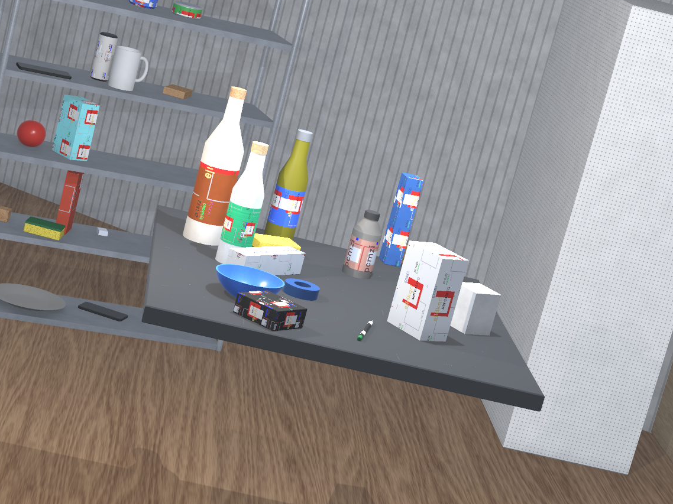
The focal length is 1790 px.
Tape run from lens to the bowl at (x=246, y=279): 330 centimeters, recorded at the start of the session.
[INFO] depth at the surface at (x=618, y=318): 527 centimeters
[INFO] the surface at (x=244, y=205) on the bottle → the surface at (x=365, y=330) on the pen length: 38 centimeters
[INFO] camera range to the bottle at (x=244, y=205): 342 centimeters
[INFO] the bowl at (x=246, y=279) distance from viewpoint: 330 centimeters
